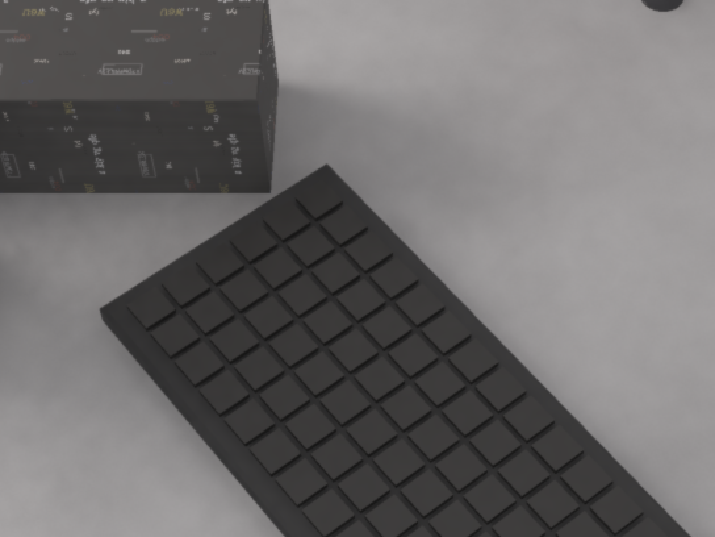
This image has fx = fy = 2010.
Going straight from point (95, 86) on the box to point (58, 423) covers 15.3 cm.
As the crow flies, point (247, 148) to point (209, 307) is 7.9 cm.
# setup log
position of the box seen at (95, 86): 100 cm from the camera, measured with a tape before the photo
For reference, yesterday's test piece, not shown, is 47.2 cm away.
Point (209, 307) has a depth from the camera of 99.6 cm.
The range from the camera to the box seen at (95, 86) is 100 cm.
